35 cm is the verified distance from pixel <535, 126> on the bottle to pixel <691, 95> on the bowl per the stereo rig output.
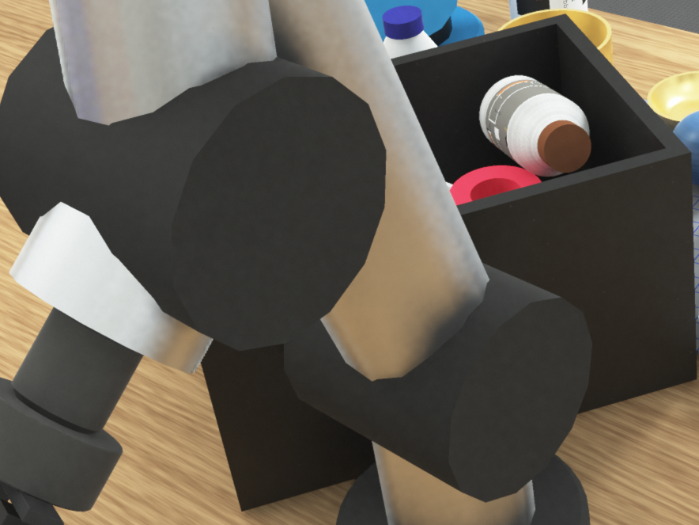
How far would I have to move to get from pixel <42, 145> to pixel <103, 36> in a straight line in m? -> 0.062
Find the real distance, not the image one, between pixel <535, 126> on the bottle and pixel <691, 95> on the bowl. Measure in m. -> 0.35
